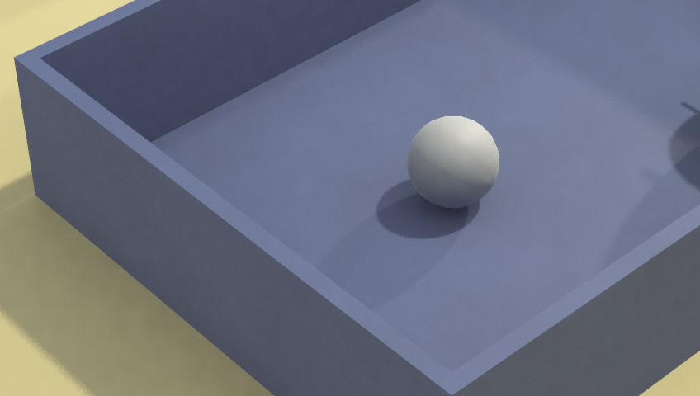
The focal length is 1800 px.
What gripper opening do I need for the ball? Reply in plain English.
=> 3.9 centimeters, roughly.
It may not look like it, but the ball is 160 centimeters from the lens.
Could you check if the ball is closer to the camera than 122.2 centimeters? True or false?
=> False
